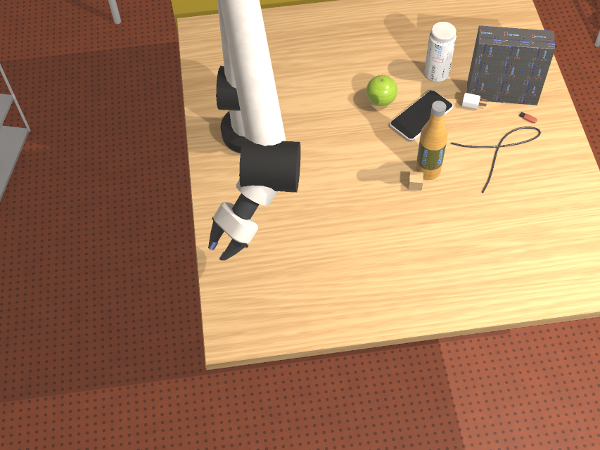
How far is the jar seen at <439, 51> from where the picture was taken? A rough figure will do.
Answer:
7 ft
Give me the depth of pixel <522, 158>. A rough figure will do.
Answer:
7 ft
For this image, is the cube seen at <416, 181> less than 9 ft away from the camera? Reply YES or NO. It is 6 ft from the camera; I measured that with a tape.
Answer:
YES
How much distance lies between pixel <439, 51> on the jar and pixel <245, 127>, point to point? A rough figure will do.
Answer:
2 ft
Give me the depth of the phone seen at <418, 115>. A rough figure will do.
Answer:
6 ft
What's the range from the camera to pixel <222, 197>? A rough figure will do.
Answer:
6 ft
